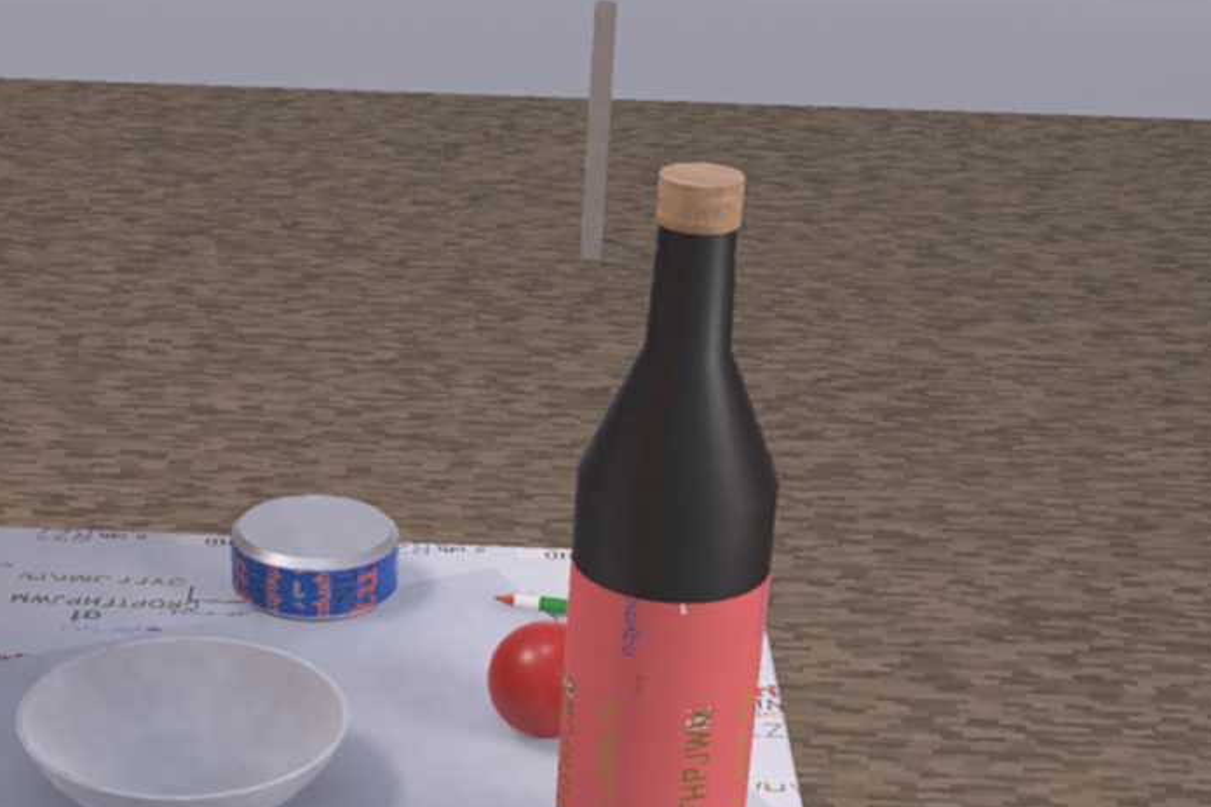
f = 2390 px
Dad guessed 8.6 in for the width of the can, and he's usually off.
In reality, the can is 3.2 in wide.
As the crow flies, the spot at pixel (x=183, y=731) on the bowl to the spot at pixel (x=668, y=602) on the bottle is 11.2 in.
